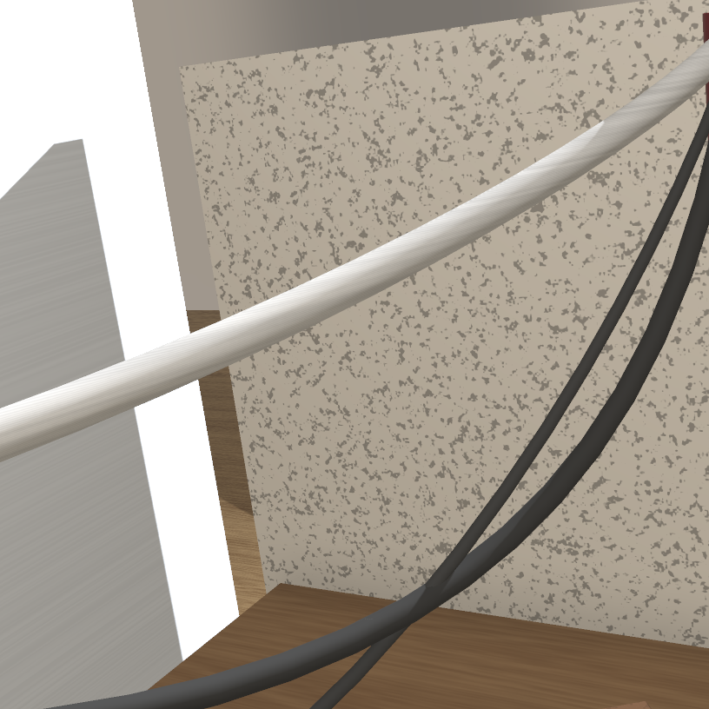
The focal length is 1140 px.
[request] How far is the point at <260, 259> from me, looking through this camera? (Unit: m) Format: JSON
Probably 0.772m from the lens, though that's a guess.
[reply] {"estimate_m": 0.622}
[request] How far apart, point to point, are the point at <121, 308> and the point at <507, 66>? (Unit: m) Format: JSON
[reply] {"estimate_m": 0.254}
